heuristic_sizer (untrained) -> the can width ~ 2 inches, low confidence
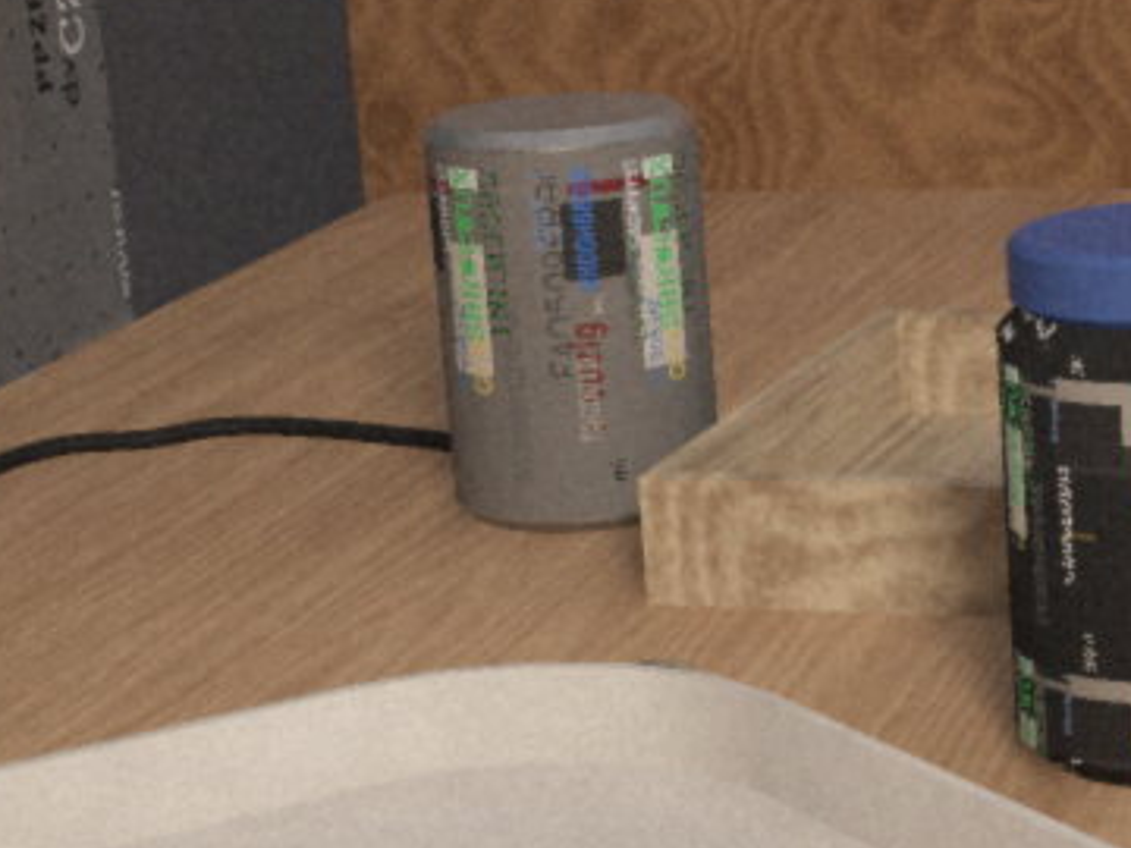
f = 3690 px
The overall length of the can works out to 4.7 inches.
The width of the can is 2.8 inches.
